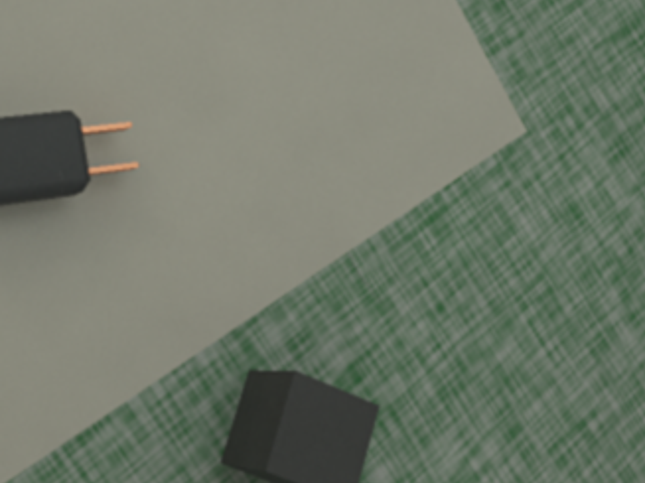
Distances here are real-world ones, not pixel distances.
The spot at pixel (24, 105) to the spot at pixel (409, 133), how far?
~14.1 centimetres
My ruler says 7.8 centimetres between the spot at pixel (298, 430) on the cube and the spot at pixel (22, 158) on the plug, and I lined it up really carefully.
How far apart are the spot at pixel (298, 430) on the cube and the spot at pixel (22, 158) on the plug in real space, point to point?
7.8 centimetres
